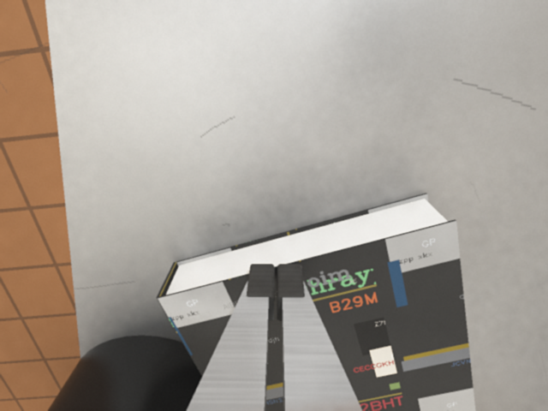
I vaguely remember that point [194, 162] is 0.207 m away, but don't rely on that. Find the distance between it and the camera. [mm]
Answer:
Roughly 141 mm.
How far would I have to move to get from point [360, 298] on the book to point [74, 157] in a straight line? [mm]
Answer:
Roughly 134 mm.
